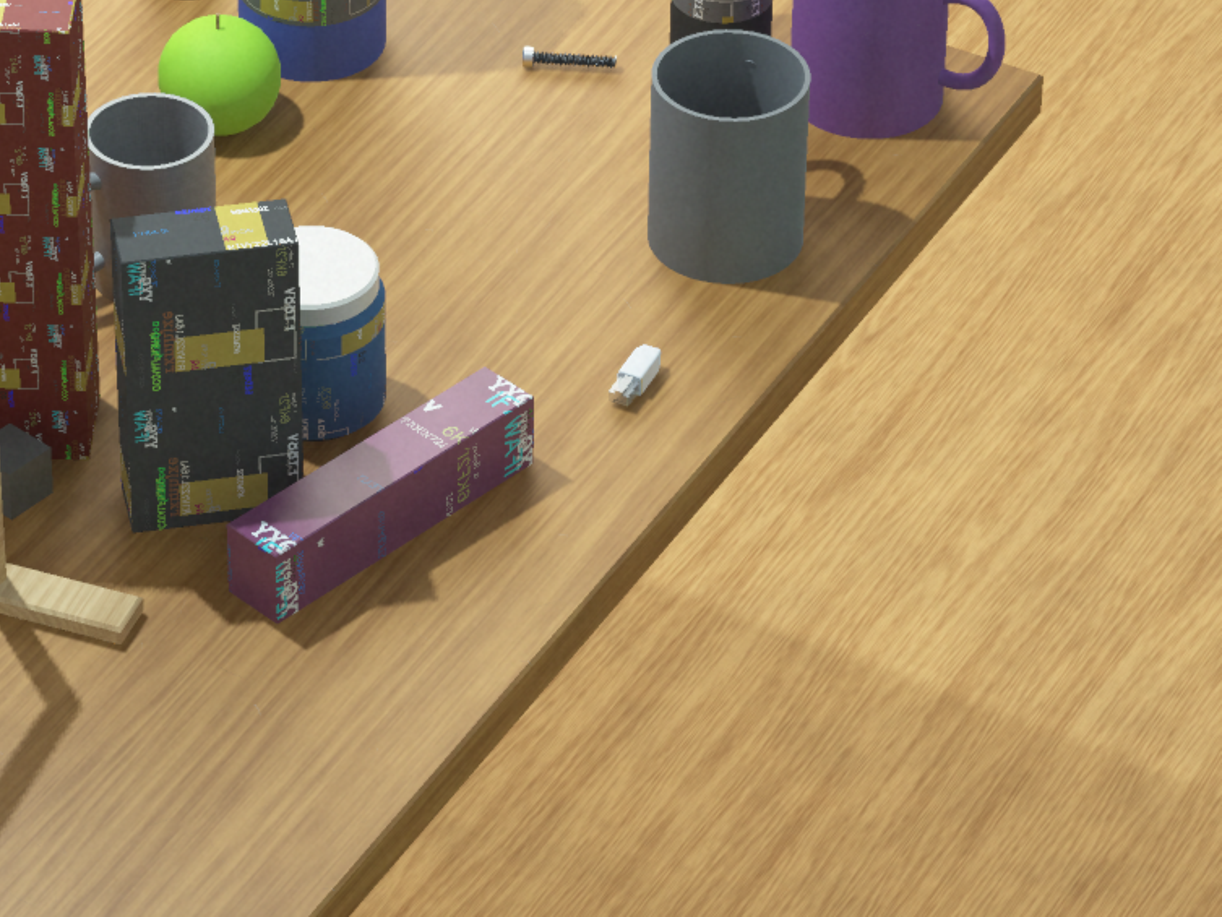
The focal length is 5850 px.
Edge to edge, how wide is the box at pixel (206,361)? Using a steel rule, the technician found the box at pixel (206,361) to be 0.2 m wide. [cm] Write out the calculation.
True size ≈ 20.0 cm, as given
Answer: 20.0 cm
